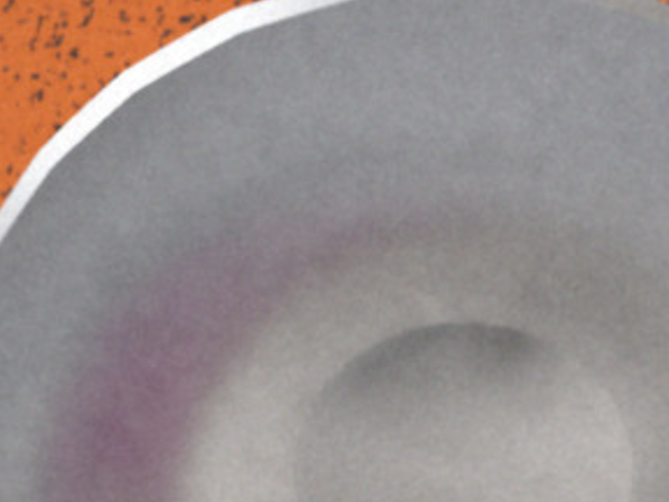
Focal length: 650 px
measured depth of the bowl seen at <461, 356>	13.6 centimetres
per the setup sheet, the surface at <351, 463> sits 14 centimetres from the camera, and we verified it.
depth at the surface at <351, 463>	14 centimetres
